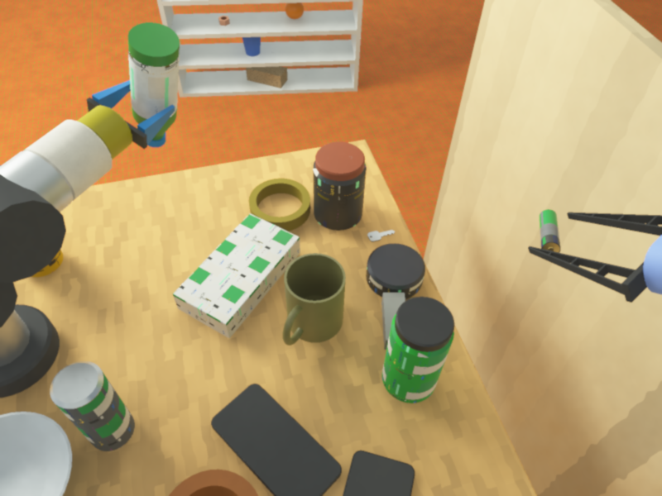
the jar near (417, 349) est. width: 6.6 cm
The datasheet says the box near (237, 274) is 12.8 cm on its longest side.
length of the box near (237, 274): 12.8 cm
